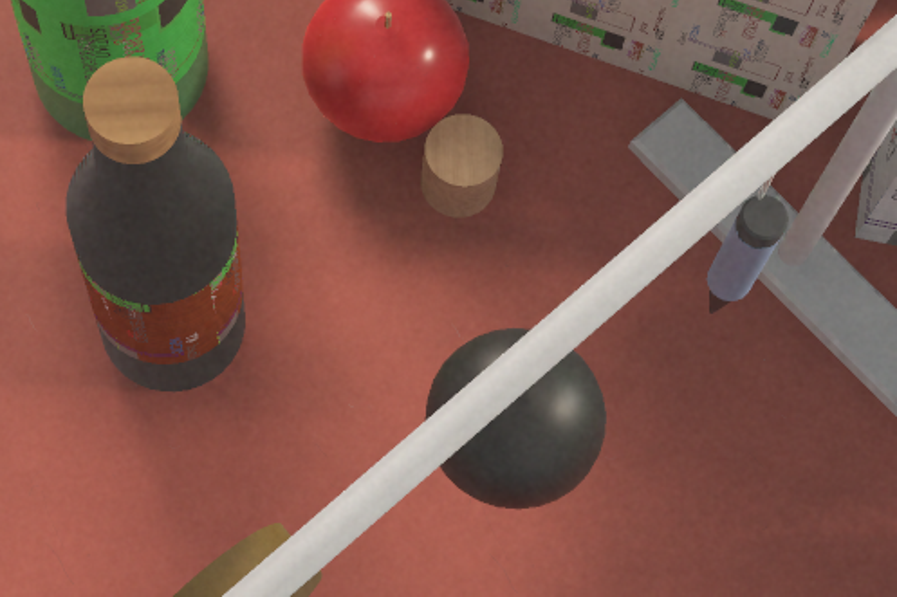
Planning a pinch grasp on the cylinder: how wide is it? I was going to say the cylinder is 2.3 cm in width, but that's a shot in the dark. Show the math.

Distance from the camera ≈ 89.2 cm
Edge pixels: (424, 158), (497, 173)
Size in pixels = √((497 − 424)² + (173 − 158)²) = 75 px
Focal length ≈ 2200 px
Real size = distance from the camera × size in pixels / focal length = 89.2 × 75 / 2200 = 3.0 cm
